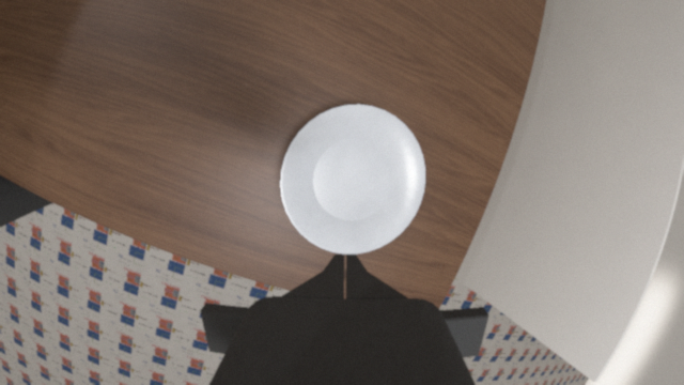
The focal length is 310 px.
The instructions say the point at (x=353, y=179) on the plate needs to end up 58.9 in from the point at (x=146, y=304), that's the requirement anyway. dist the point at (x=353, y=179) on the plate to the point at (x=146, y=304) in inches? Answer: ~54.4 in
